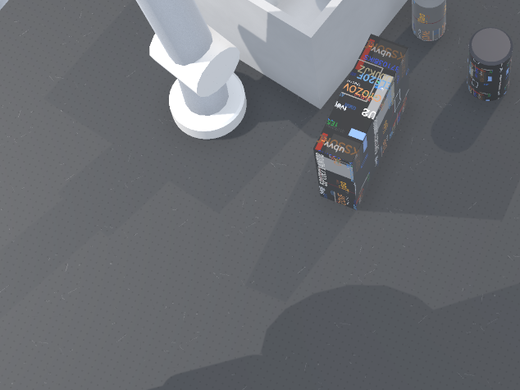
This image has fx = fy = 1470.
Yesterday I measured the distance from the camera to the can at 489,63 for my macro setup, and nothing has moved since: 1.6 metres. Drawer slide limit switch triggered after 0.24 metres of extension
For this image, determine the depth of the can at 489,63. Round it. The z-distance from the camera to the can at 489,63 is 1.6 metres.
